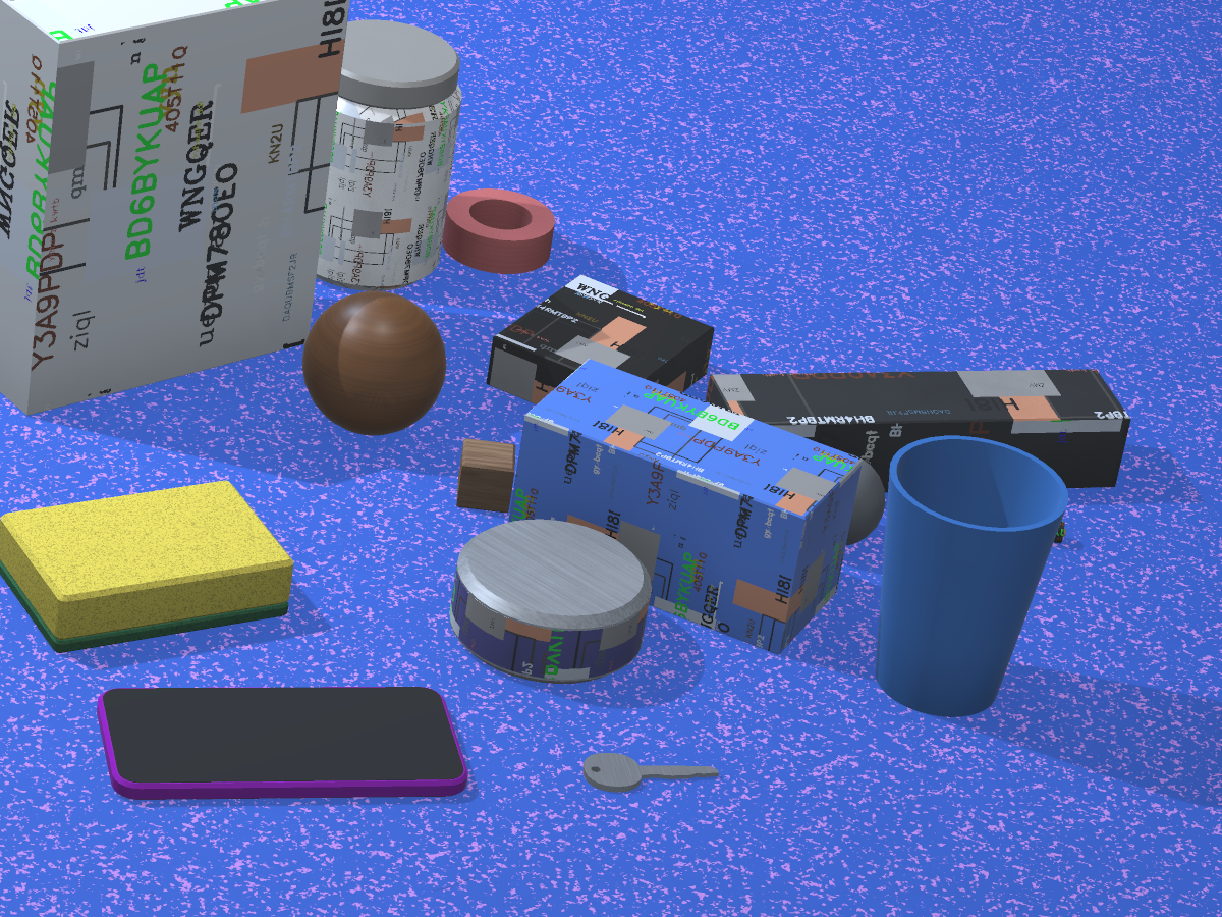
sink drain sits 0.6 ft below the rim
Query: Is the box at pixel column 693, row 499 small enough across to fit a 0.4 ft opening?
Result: Yes
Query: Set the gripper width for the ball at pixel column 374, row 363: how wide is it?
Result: About 0.2 ft
